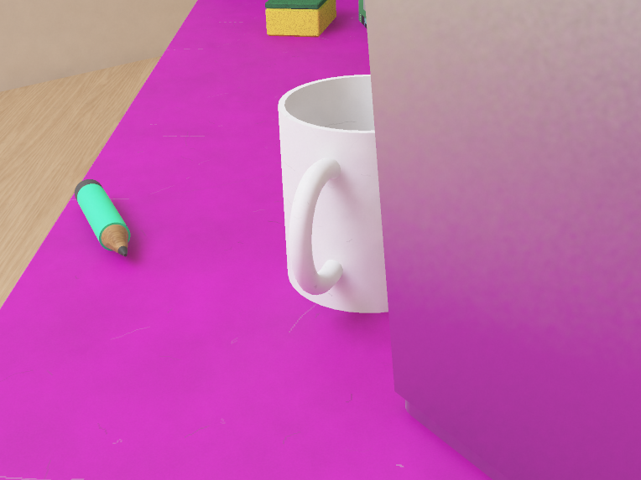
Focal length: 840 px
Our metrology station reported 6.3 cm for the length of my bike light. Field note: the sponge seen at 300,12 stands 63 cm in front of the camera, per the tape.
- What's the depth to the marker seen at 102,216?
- Depth: 34.4 cm.
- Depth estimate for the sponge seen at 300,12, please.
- It's 63 cm away.
